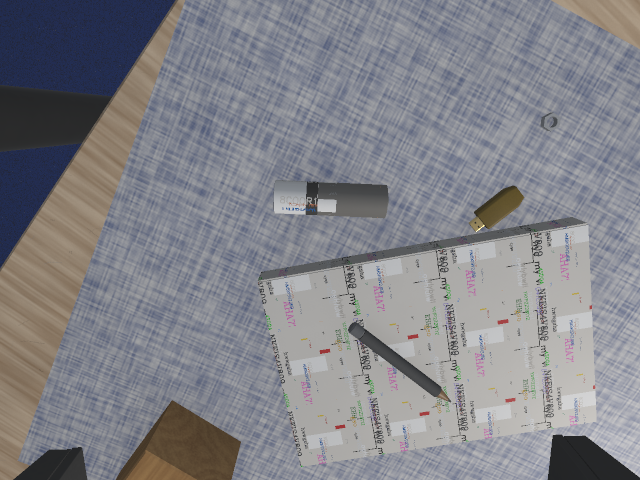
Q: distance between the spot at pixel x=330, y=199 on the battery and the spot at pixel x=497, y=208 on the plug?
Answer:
10.8 cm
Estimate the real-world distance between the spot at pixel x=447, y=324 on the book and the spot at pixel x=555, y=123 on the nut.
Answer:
14.3 cm
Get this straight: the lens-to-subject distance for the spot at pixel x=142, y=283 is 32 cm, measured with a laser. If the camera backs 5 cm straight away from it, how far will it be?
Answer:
37 cm
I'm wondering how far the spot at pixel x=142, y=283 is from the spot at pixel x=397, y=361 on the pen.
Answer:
18 cm
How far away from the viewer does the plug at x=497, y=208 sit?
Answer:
29.7 cm
